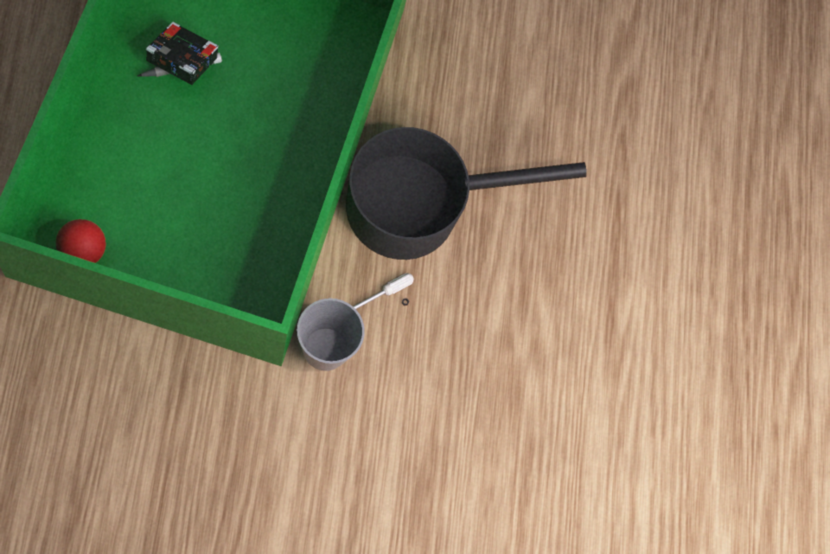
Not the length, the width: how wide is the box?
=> About 0.09 meters.
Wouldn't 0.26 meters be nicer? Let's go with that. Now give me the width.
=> About 0.09 meters.
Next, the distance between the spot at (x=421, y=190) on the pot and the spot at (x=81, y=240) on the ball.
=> About 0.49 meters.
